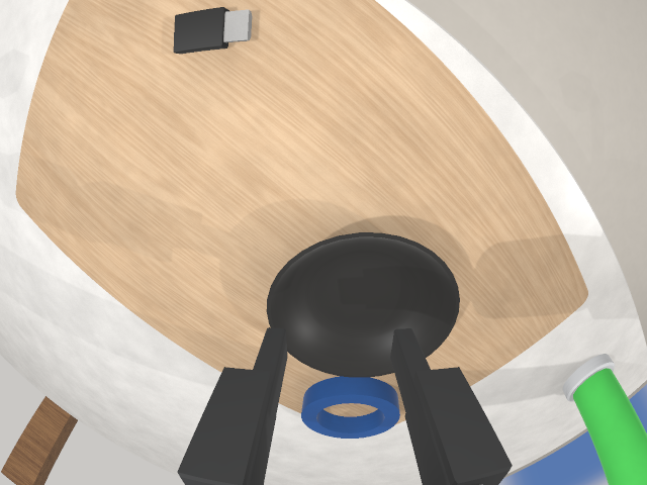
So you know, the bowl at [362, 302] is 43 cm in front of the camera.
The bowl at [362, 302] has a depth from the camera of 43 cm.
